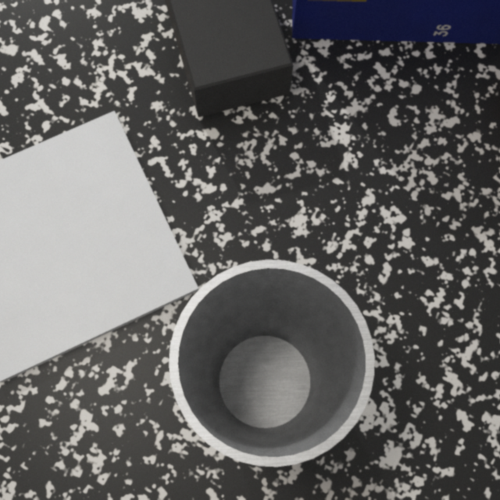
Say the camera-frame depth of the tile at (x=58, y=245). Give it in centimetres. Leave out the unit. 36.5
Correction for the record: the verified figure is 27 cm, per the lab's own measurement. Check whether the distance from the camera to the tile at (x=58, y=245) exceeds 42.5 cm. no
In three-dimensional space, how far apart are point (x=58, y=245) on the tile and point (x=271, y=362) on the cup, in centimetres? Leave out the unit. 8.7
